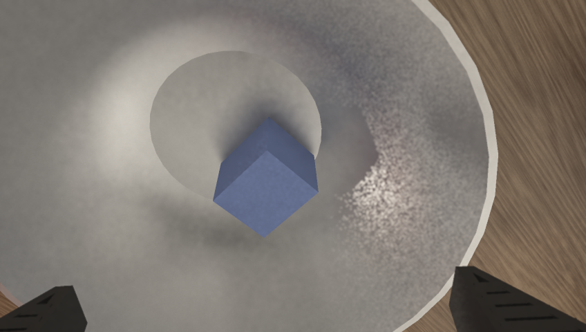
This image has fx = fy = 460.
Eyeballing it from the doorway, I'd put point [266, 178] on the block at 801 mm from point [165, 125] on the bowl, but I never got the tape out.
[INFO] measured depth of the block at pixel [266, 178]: 193 mm
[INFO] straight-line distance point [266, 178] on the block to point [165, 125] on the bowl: 57 mm
